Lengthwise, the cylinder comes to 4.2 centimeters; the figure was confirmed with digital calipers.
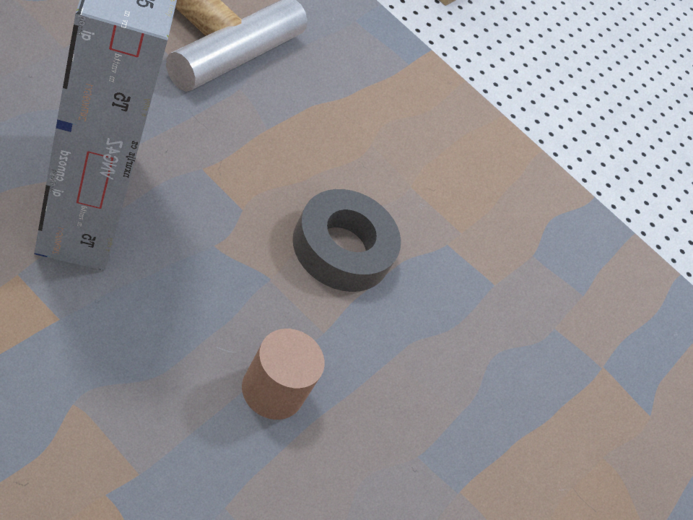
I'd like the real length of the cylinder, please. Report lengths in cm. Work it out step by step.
Physical span ~ 4.2 cm (your figure)
Answer: 4.2 cm
